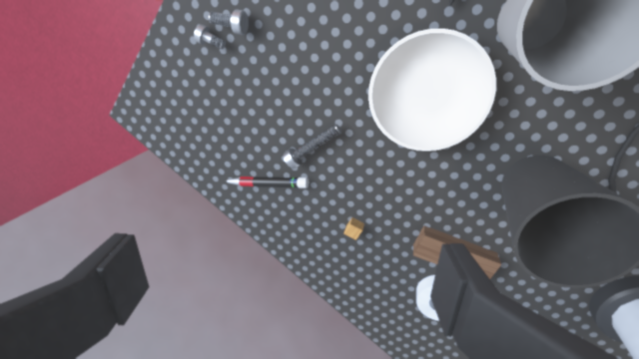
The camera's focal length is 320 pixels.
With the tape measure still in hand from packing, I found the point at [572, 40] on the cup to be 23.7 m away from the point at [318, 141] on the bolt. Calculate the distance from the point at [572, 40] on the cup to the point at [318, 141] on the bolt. Roughly 23.7 cm. The 23.7 m figure must have the wrong number or unit.
